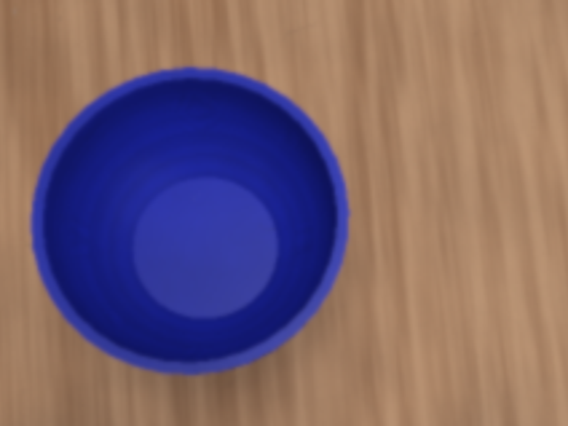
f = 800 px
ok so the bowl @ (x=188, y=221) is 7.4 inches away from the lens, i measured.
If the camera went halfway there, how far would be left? 3.7 inches
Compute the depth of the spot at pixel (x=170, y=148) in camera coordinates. approximately 7.4 inches
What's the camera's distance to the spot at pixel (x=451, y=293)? approximately 7.3 inches
